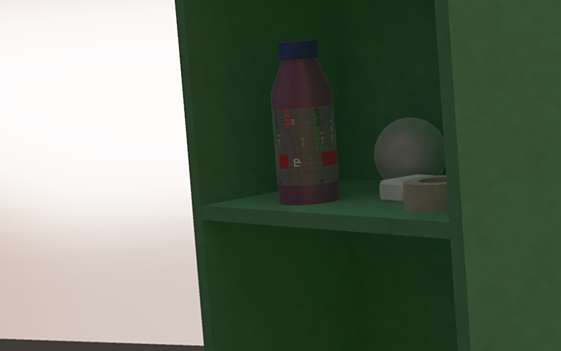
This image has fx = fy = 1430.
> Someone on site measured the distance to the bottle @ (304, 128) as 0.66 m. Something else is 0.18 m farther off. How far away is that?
0.84 m
